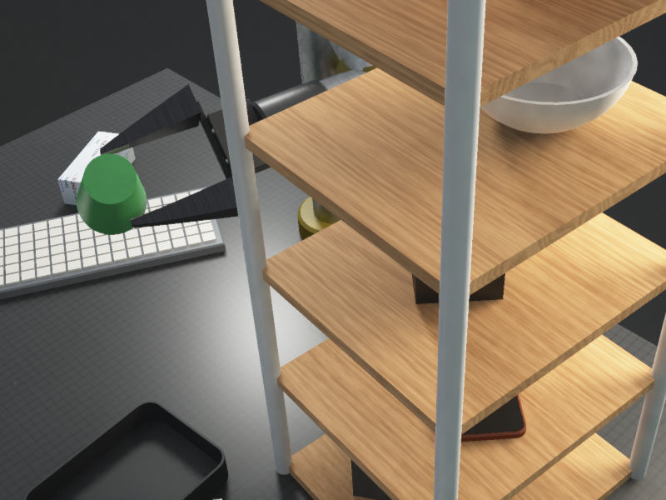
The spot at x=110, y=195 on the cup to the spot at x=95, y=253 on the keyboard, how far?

Looks like 34 cm.

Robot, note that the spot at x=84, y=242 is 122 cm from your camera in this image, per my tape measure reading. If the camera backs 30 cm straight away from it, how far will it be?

That would be 152 cm.

